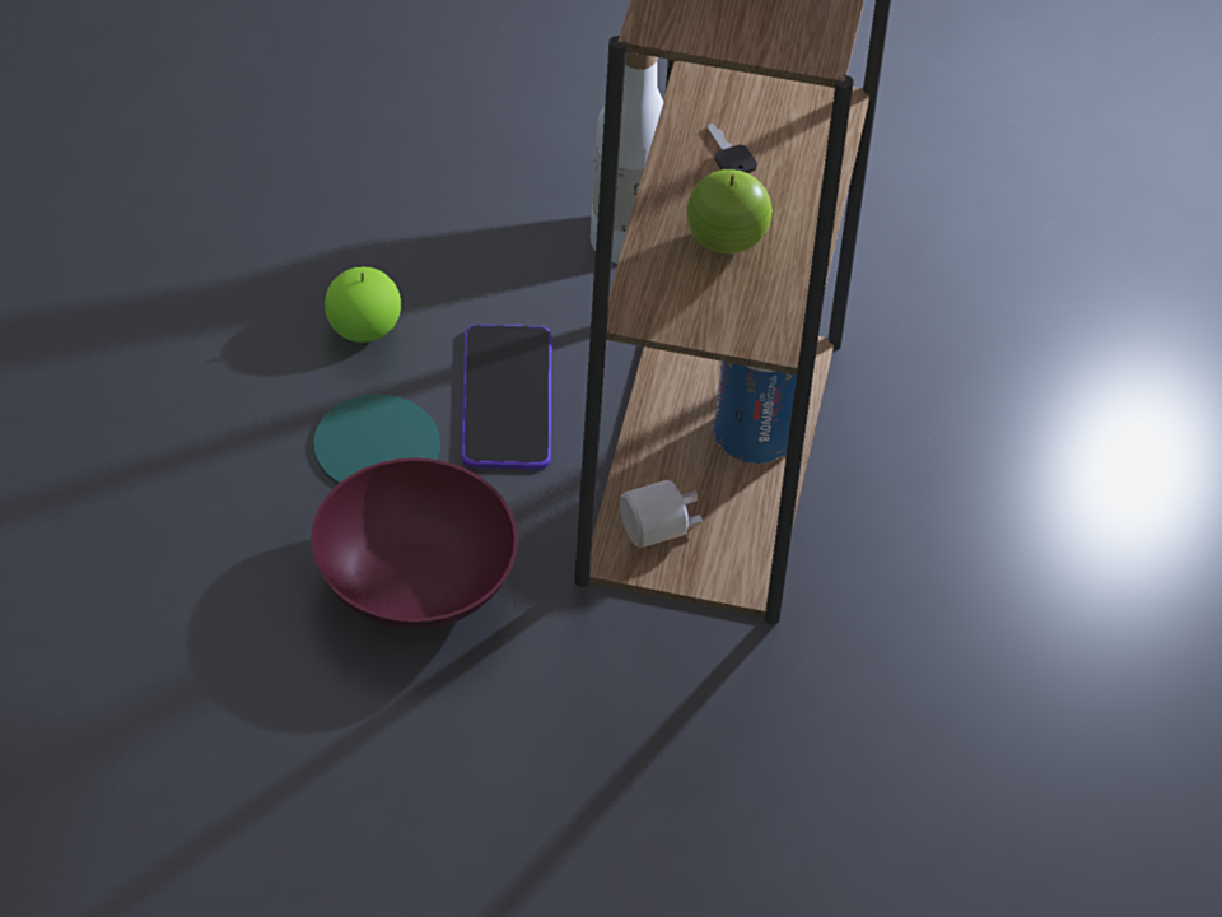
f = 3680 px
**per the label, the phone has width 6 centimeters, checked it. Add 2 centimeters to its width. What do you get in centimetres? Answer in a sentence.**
It works out to 8 centimeters.

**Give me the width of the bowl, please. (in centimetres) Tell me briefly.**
14 centimeters

